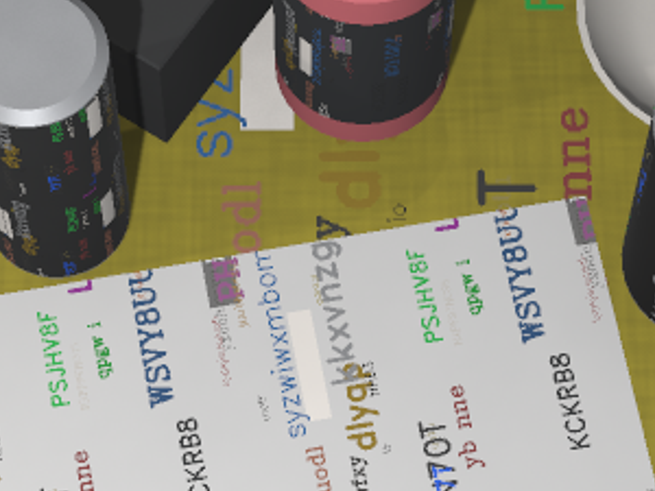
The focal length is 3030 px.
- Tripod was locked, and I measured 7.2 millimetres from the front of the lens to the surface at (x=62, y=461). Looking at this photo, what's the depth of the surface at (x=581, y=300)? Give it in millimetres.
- The surface at (x=581, y=300) sits about 1116 millimetres away.
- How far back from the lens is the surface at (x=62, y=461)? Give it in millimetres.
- Roughly 1090 millimetres. The 7.2 millimetres figure must have the wrong number or unit.
